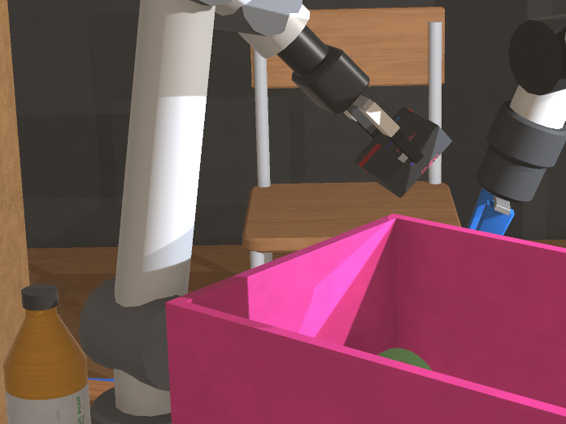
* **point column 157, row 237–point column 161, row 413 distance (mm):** 171
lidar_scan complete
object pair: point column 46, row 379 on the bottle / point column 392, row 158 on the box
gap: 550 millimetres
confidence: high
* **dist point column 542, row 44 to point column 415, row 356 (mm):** 347
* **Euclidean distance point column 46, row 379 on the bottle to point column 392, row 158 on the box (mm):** 550
